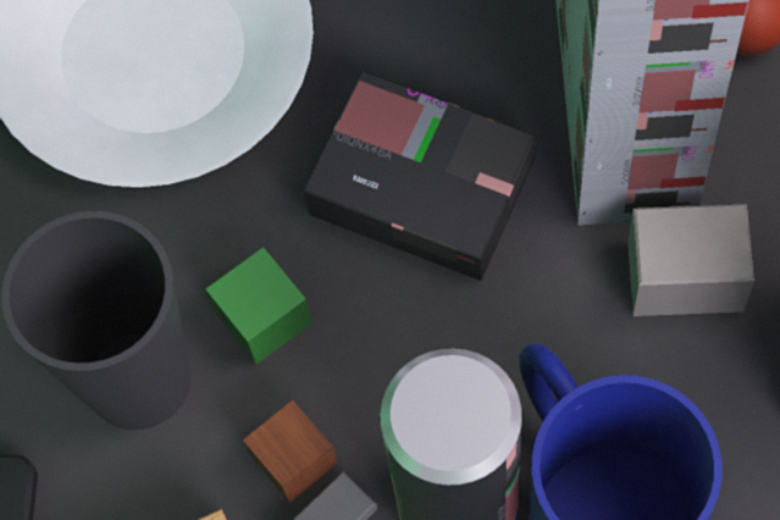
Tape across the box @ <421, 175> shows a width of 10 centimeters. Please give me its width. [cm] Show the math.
True size ≈ 10.0 cm, as given
Answer: 10.0 cm
